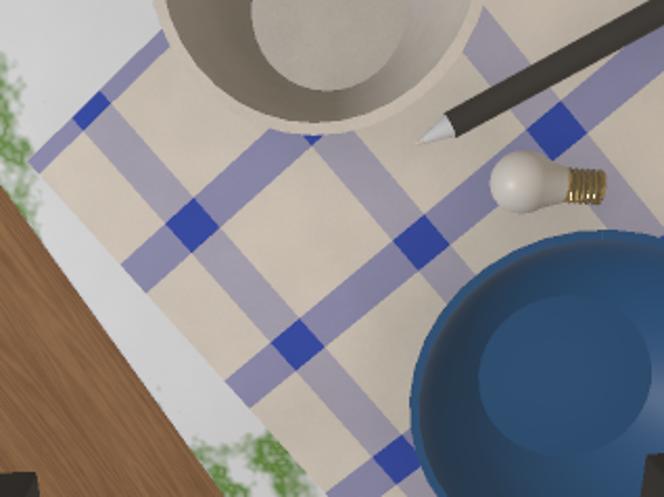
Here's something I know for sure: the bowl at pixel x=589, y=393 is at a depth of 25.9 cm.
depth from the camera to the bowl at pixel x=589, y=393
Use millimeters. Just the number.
259
